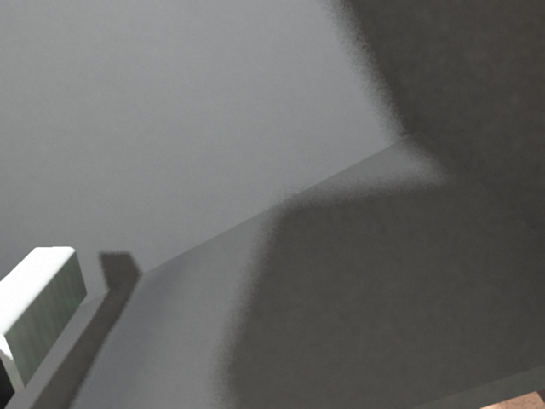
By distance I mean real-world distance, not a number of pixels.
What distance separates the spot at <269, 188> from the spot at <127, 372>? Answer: 56 mm
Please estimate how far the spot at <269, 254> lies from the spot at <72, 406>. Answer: 52 mm
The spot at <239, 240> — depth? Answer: 103 mm
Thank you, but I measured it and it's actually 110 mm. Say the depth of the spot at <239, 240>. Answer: 110 mm
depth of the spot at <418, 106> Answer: 92 mm
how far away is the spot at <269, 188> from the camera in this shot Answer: 115 mm
